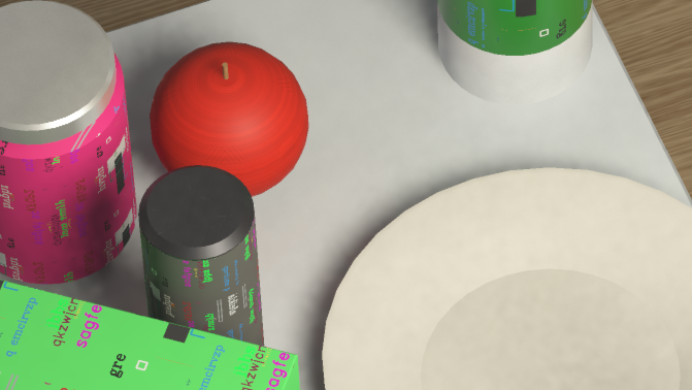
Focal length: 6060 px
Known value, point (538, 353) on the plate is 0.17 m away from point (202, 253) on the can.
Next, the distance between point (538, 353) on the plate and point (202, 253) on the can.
0.17 m.
